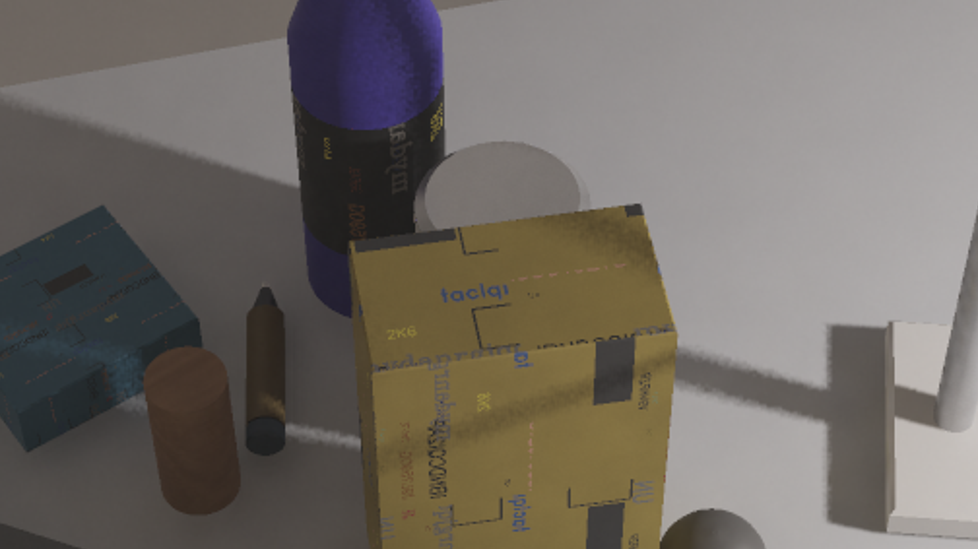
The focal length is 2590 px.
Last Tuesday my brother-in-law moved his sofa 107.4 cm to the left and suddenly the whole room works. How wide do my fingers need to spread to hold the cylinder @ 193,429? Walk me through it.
Distance ≈ 99.5 cm
Edges: (152, 437), (232, 424)
Size in the image = sqrt((232 - 152)^2 + (437 - 424)^2) = 81 px
Physical size = distance * size in the image / focal length = 99.5 * 81 / 2590 = 3.1 cm
